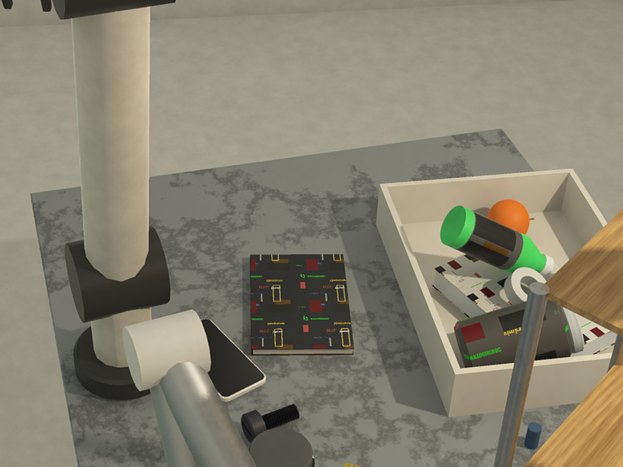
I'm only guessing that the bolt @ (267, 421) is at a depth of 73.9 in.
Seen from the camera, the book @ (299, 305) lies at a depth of 62.4 in.
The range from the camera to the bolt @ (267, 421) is 54.9 in.
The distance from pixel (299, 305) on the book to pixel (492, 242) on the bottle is 10.8 in.
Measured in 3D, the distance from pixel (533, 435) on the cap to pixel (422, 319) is 8.7 in.
